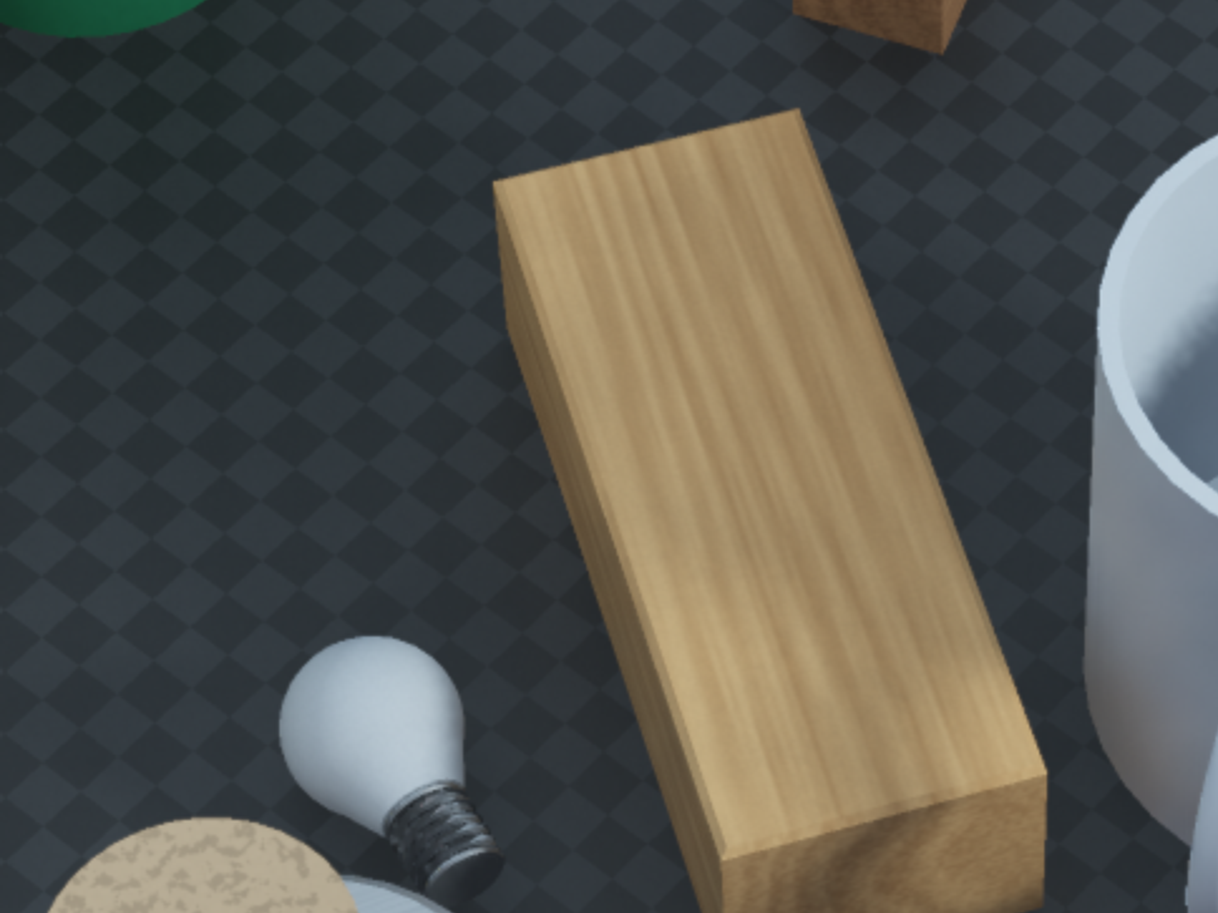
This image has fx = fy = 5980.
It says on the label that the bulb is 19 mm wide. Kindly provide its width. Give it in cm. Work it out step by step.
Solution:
Real span = 1.9 cm (your figure)
No estimate is needed, so the answer is 1.9 cm.
